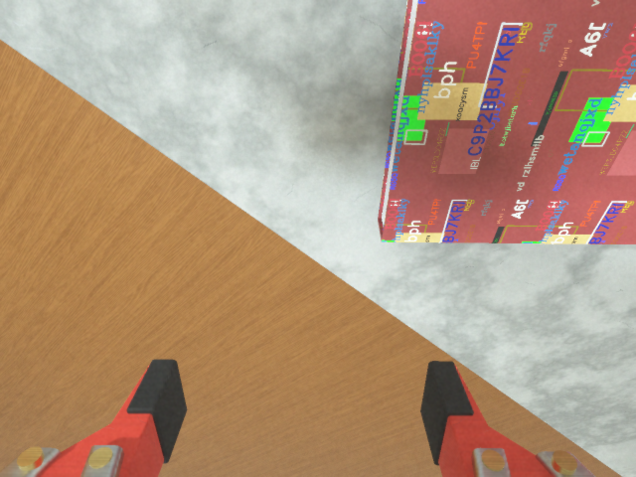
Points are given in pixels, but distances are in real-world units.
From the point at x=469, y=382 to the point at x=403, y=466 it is 106.4 cm.
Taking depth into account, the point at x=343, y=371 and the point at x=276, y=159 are 171.6 cm apart.
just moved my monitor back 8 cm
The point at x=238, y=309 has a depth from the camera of 150.8 cm.
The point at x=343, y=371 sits 179.3 cm from the camera.
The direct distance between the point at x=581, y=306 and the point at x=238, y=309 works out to 133.7 cm.
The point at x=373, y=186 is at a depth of 21.5 cm.
